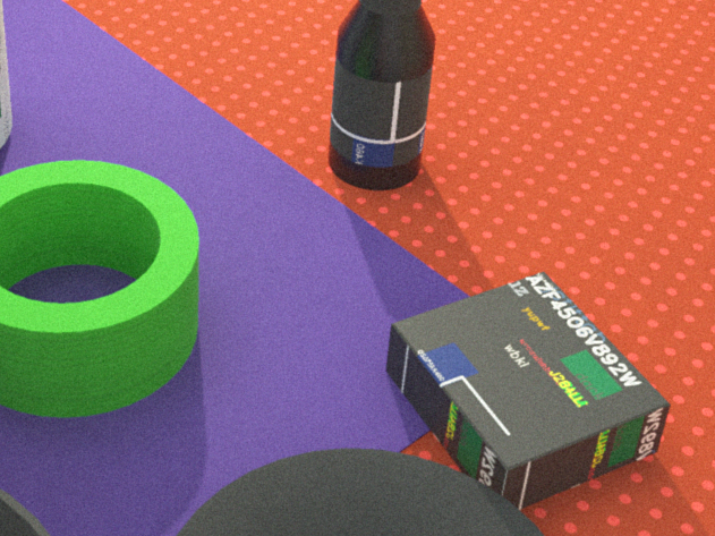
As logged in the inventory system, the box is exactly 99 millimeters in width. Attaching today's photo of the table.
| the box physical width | 99 millimeters |
